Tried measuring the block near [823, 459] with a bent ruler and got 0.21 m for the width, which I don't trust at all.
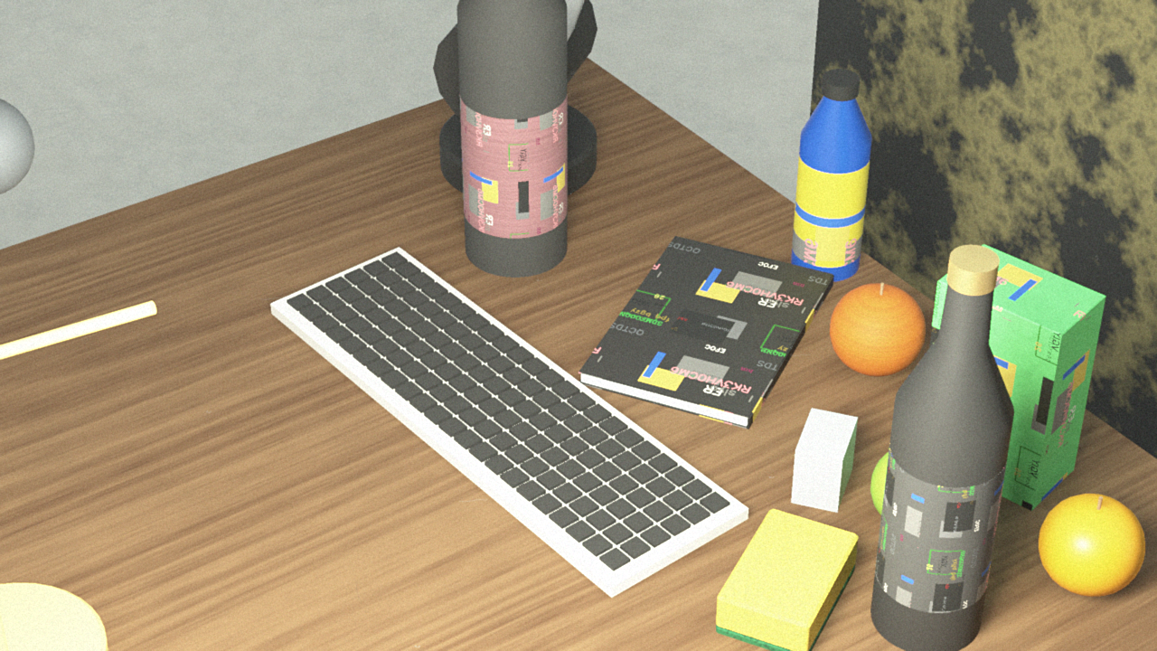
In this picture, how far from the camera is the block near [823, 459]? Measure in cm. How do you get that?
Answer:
Physical span ~ 4.3 cm
Opposite edges: (795, 454), (851, 465)
Apparent span = sqrt((851 - 795)**2 + (465 - 454)**2) = 57 px
Focal length ~ 2130 px
Depth = focal length * physical span / apparent span = 2130 * 4.3 / 57 = 160.7 cm
